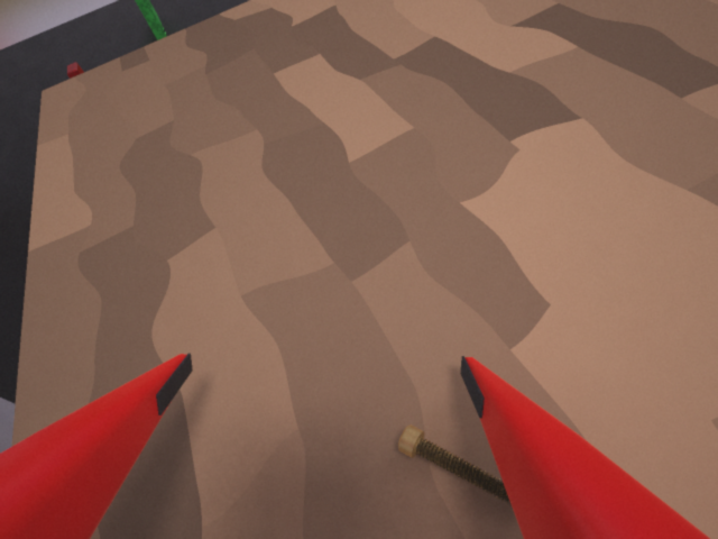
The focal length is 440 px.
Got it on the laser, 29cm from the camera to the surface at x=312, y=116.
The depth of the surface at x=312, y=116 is 29cm.
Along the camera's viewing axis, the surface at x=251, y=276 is 21.5cm out.
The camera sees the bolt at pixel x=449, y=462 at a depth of 13.8cm.
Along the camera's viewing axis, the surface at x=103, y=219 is 27.1cm out.
